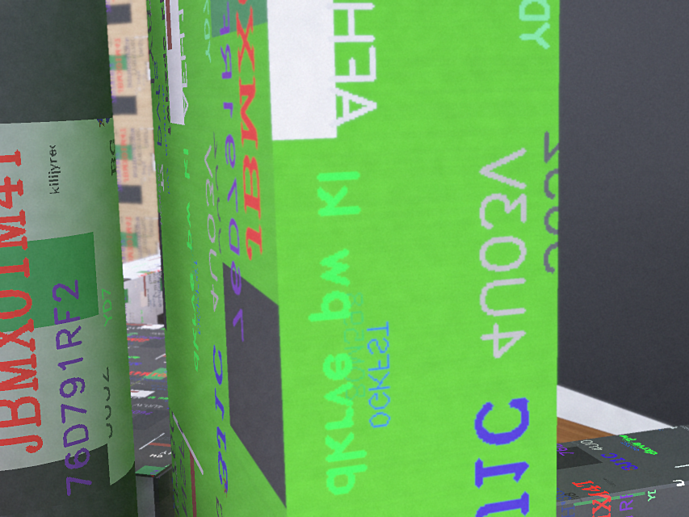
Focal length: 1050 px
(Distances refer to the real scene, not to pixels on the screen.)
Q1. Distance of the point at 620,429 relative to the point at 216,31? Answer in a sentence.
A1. The segment joining the point at 216,31 and the point at 620,429 has a length of 32 centimeters.

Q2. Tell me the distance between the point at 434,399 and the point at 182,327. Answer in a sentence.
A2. The straight-line distance between the point at 434,399 and the point at 182,327 is 12.9 centimeters.

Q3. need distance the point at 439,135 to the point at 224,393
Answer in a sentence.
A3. The straight-line distance between the point at 439,135 and the point at 224,393 is 9.3 centimeters.

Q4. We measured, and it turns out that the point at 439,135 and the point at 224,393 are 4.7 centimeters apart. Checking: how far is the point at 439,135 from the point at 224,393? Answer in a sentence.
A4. A straight line from the point at 439,135 to the point at 224,393 would be 4.7 centimeters long.

